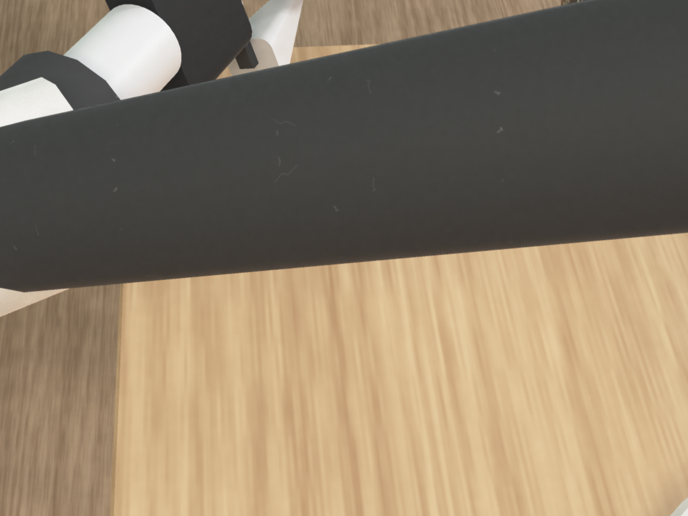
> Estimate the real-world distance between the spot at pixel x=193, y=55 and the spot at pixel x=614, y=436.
The segment joining the spot at pixel x=193, y=55 and the spot at pixel x=614, y=436 has a length of 26.8 centimeters.
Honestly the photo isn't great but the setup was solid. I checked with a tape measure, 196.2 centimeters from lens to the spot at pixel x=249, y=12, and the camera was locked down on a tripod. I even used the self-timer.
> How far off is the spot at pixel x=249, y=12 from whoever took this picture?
The camera is separated from the spot at pixel x=249, y=12 by 196.2 centimeters.
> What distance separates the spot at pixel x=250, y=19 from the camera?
Seen from the camera, the spot at pixel x=250, y=19 lies at a depth of 64.7 centimeters.
